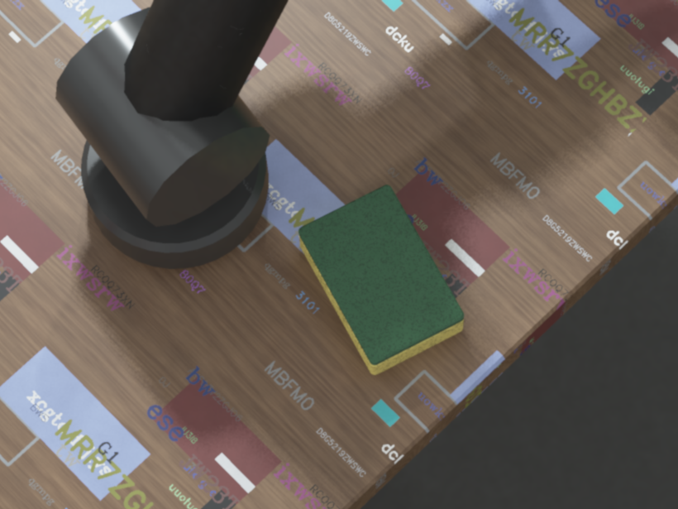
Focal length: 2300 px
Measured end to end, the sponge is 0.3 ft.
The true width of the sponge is 0.2 ft.
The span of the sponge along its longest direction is 0.3 ft.
